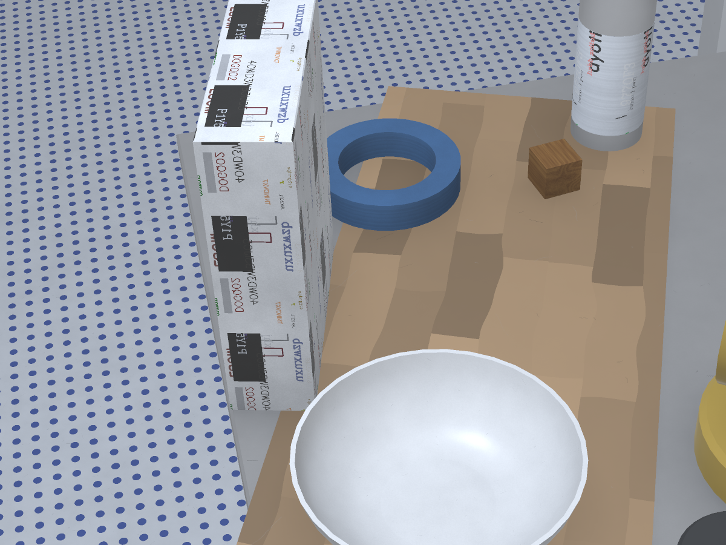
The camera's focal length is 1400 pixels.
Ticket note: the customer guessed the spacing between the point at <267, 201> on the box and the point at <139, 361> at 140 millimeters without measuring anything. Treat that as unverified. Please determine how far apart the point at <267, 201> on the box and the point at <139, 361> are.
1427 millimeters
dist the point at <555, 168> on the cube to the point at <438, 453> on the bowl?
283 millimeters
